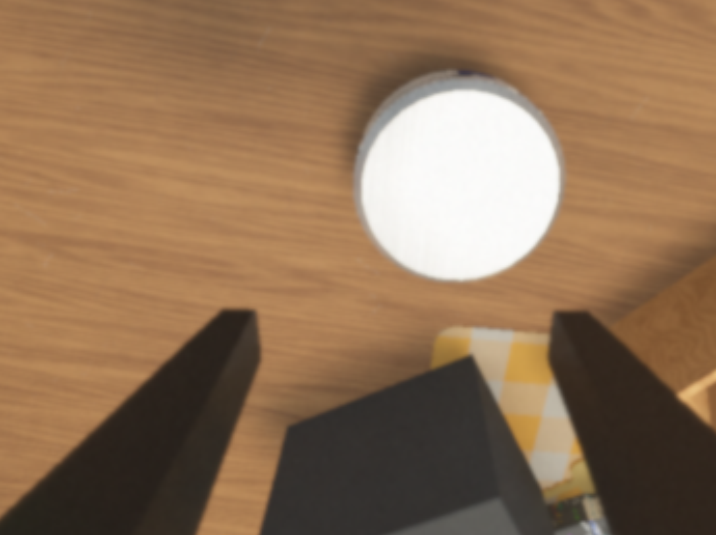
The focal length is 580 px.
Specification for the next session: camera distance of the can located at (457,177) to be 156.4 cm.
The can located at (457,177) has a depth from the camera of 22.6 cm.
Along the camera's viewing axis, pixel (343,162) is 26.3 cm out.
